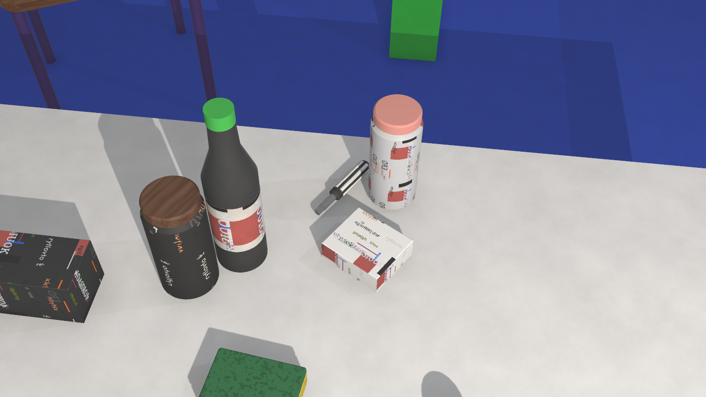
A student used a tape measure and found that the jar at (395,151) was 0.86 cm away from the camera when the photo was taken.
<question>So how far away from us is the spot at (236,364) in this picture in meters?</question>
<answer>0.778 m</answer>
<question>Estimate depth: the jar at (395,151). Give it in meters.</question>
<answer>That 0.86 cm doesn't fit this picture. I'd estimate 0.864 m.</answer>
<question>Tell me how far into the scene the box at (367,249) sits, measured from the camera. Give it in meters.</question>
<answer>0.875 m</answer>
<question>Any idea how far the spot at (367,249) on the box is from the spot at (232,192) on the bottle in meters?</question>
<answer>0.181 m</answer>
